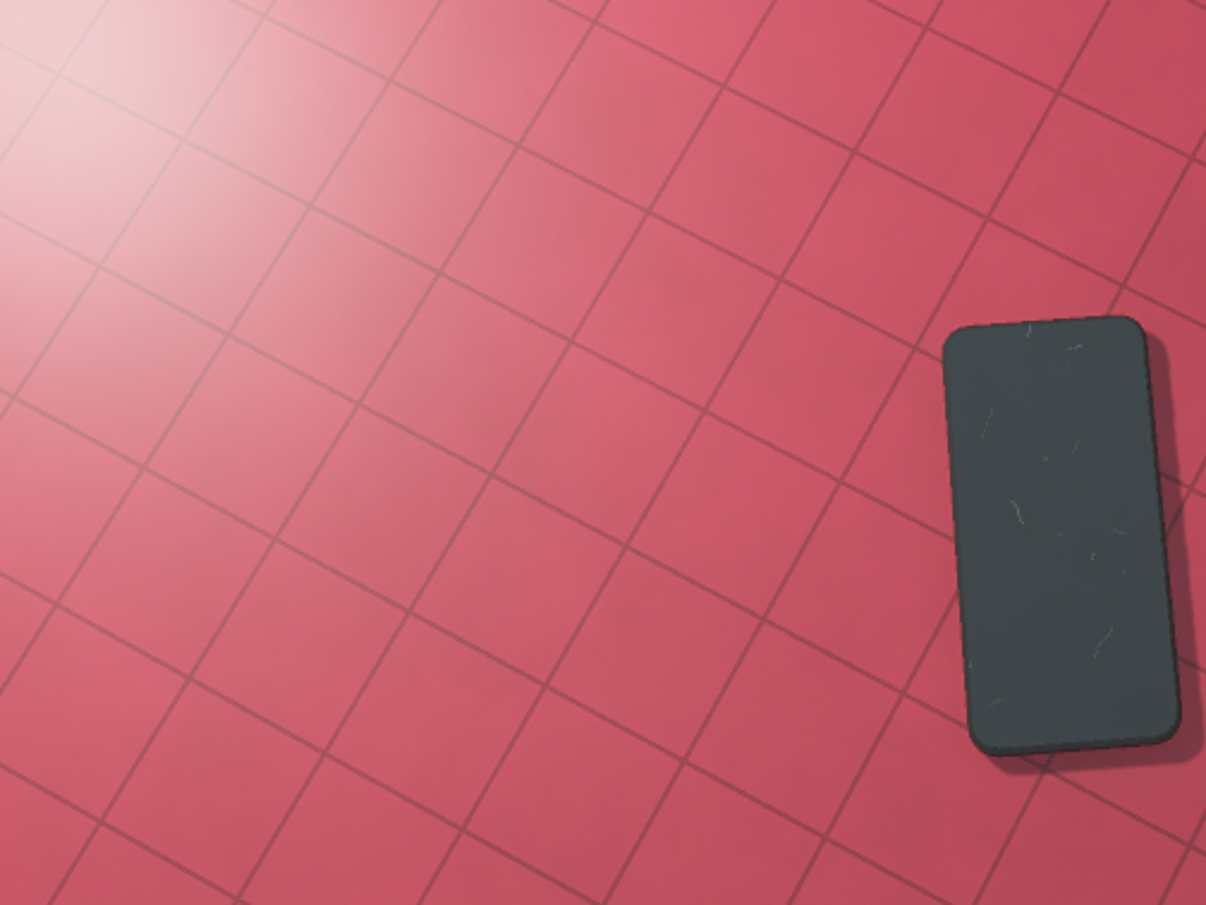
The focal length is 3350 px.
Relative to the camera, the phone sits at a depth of 112.3 cm.
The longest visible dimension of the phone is 14.5 cm.
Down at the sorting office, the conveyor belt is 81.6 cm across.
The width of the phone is 7 cm.
